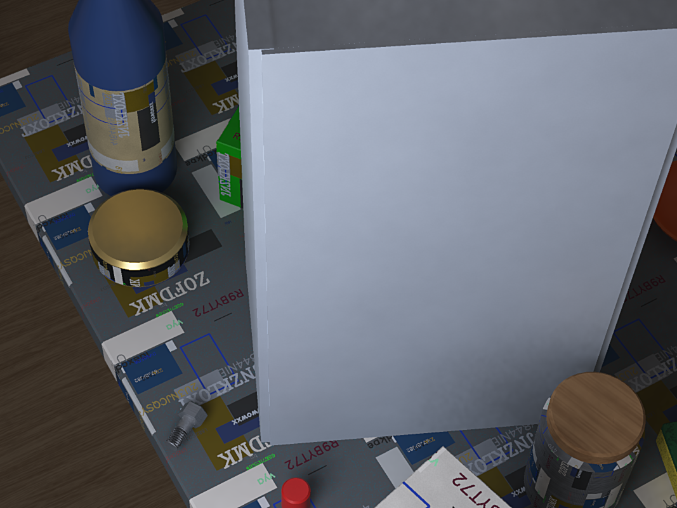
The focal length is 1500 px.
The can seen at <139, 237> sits 127 centimeters from the camera.
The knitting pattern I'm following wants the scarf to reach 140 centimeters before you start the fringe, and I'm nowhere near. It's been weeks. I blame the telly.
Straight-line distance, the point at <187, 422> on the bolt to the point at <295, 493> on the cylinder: 11 centimeters.
